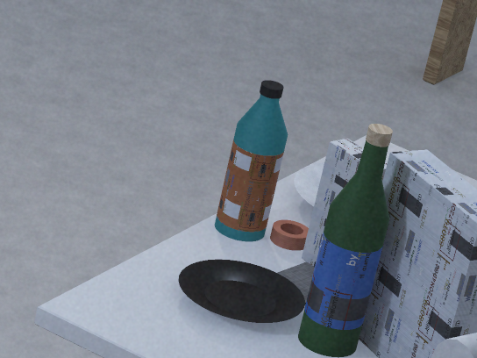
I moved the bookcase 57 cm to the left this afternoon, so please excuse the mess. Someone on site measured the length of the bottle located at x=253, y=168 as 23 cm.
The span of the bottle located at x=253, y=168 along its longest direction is 23 cm.
